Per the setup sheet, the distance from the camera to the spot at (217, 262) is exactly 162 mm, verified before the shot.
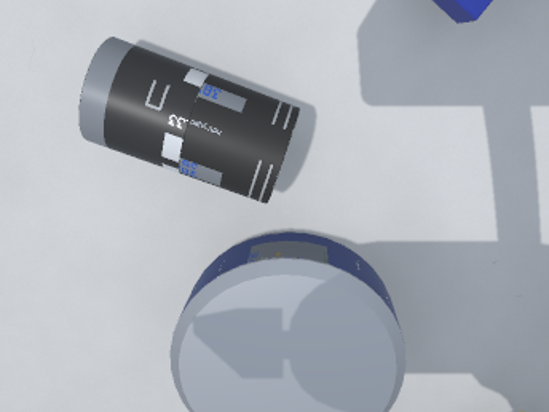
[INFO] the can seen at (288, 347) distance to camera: 148 mm
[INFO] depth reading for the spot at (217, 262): 162 mm
